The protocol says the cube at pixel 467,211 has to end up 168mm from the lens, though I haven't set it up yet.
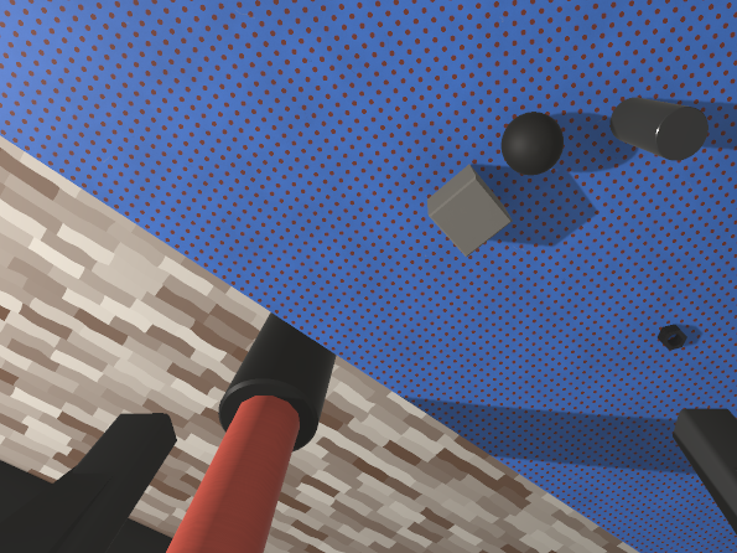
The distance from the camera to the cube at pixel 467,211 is 315mm.
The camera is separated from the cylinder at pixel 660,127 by 252mm.
